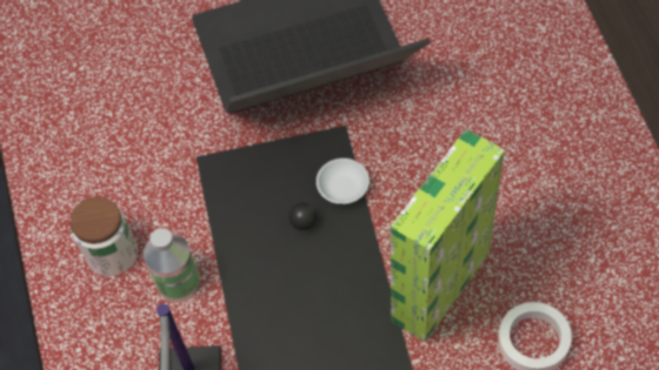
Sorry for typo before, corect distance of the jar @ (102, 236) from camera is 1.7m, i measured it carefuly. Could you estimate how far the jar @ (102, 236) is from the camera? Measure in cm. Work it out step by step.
Depth ≈ 170.0 cm (given)
Answer: 170.0 cm
